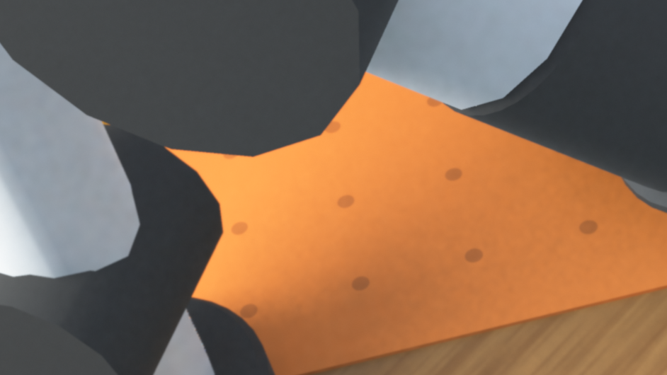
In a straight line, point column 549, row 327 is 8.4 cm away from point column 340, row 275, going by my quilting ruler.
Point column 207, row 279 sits 63.3 cm from the camera.
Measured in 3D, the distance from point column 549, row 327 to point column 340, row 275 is 8.4 cm.
